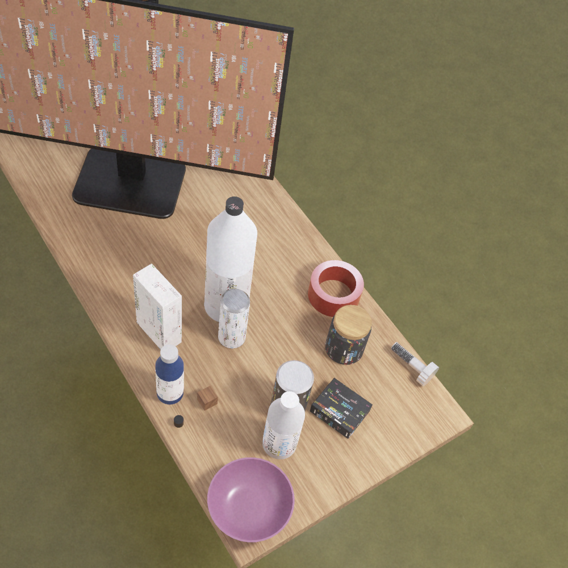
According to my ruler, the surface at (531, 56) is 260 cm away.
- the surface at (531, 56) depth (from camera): 260 cm
